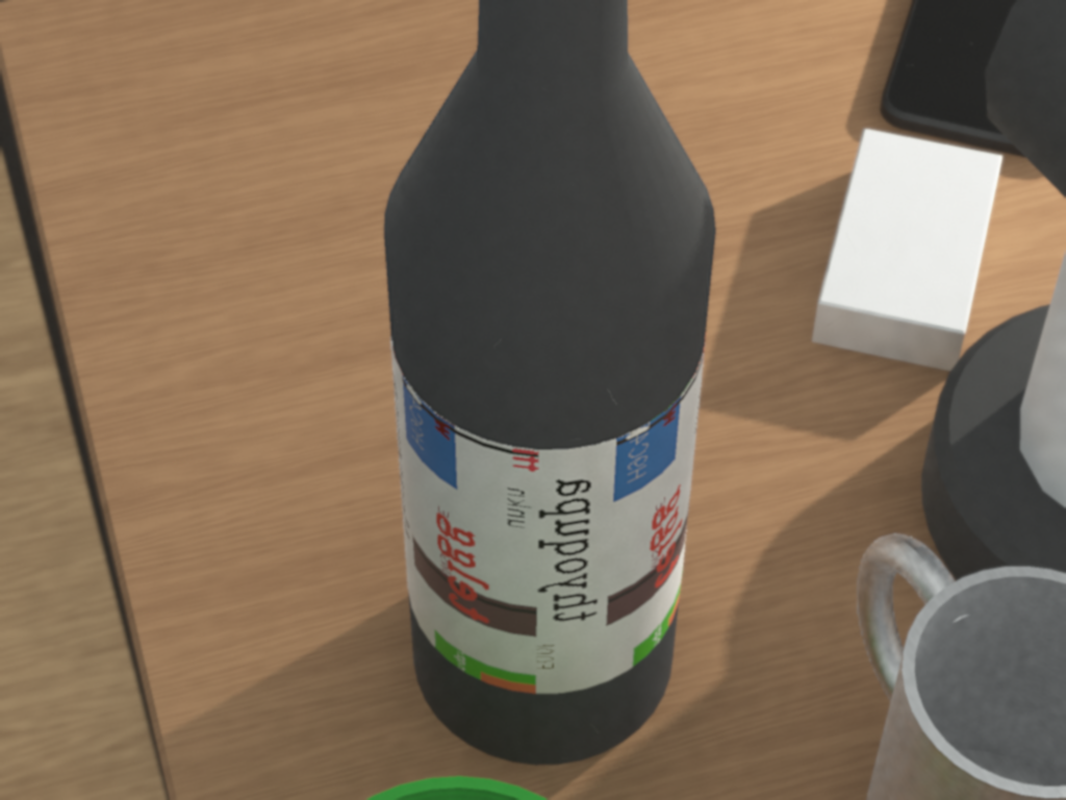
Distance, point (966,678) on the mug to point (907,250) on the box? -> 17.4 cm
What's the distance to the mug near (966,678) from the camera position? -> 62 cm
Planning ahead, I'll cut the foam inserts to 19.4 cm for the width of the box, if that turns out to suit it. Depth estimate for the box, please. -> 74.4 cm
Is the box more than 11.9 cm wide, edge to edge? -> No
